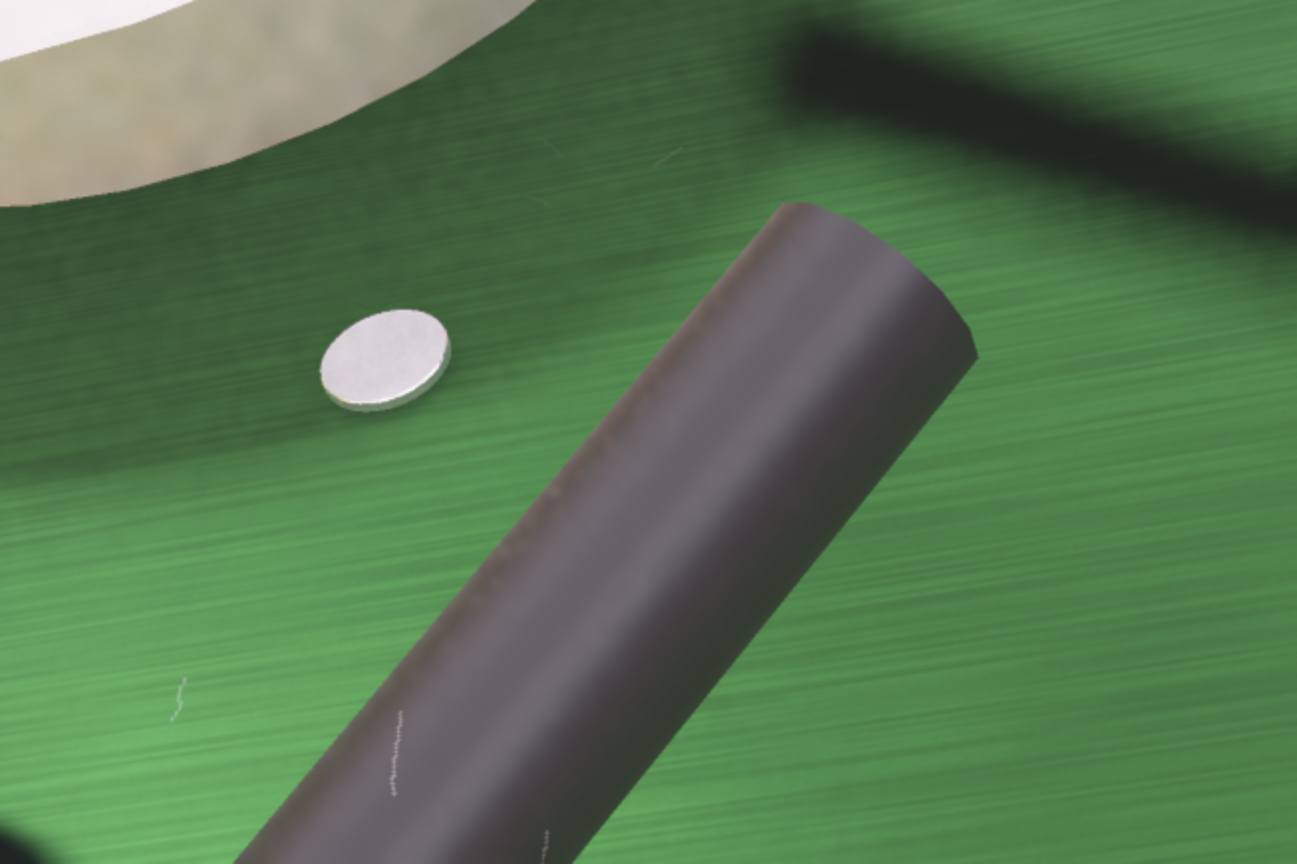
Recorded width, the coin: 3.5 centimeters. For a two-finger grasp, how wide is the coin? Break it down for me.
Actual span ≈ 3.5 cm (given)
So the width is 3.5 cm.
